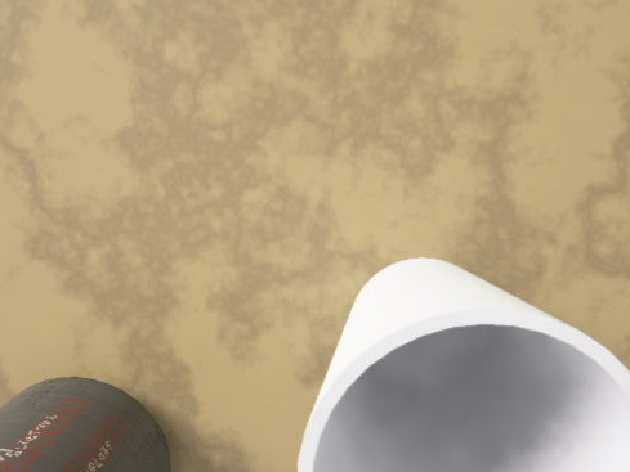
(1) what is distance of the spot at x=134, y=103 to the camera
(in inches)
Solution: around 8.6 inches
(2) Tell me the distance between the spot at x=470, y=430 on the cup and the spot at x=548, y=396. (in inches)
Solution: around 1.3 inches
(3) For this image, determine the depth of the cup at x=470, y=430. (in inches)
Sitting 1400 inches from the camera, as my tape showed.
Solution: It looks closer to 7.7 inches, so I'd double-check that 1400 inches.
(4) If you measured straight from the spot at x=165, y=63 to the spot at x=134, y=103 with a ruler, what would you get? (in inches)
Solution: around 0.7 inches
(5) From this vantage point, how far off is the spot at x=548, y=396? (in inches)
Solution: around 6.7 inches
